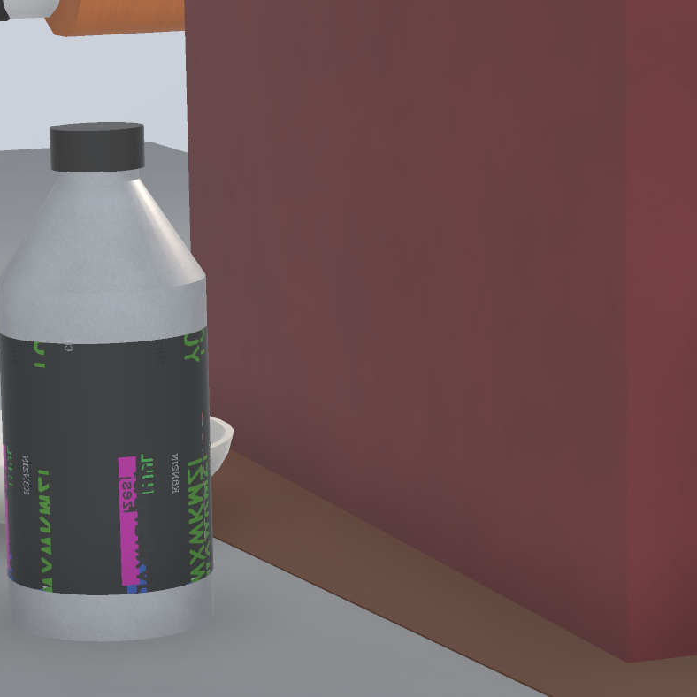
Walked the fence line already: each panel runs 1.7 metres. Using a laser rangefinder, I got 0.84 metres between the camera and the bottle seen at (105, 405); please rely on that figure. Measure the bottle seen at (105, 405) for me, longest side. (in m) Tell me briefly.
It's 0.149 metres long.
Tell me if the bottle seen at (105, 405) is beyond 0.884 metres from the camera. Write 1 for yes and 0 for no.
0
